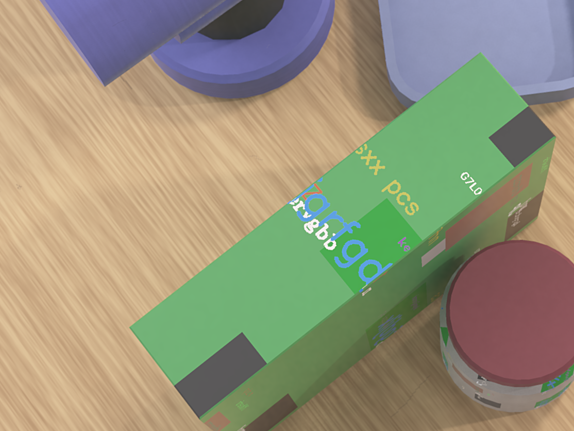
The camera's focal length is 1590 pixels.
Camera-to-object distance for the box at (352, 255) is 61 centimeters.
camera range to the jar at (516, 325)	65.2 centimeters.
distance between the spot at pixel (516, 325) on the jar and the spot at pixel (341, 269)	8.8 centimeters.
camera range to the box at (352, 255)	61 centimeters.
